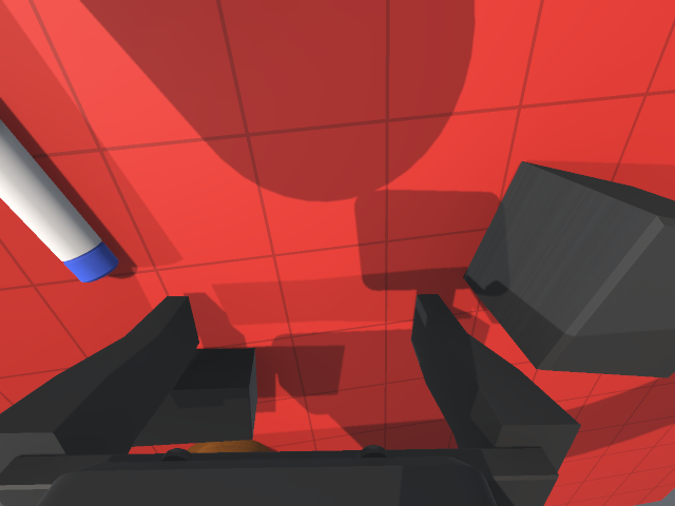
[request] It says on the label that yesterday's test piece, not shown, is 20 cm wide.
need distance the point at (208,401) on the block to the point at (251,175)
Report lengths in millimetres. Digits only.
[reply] 85
